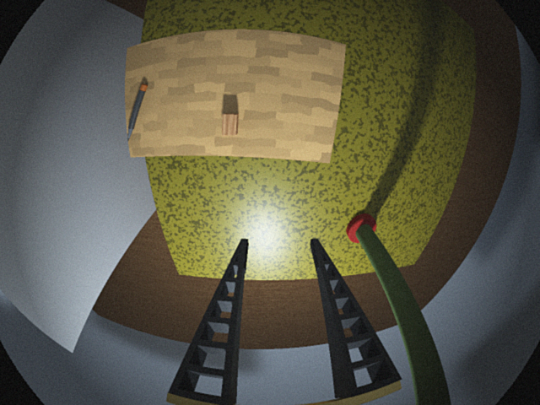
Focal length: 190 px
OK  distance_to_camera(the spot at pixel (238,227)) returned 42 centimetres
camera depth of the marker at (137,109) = 26.3 centimetres.
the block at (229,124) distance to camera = 28.2 centimetres.
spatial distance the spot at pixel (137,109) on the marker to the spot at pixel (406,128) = 55.1 centimetres.
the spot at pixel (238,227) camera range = 42 centimetres.
